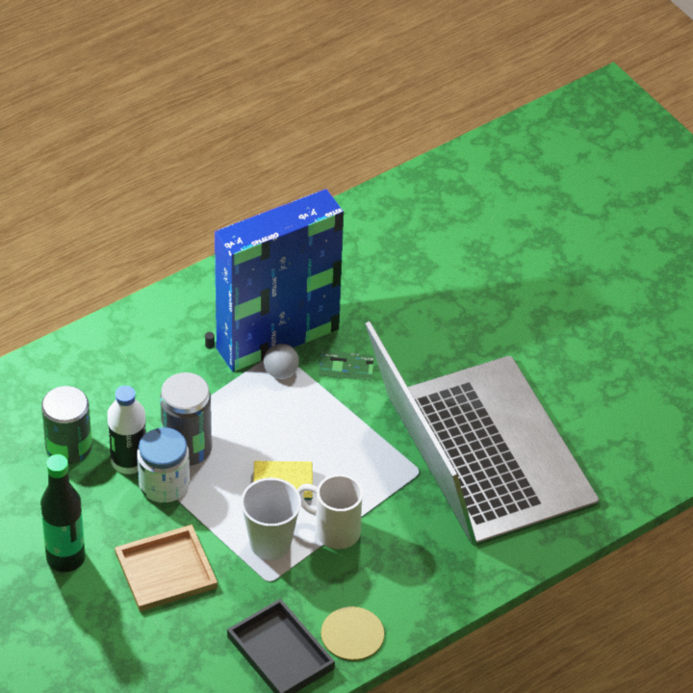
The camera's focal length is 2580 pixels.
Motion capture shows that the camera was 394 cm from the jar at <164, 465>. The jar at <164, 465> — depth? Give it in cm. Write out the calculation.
Distance = 394.0 cm (from the question)
Answer: 394.0 cm
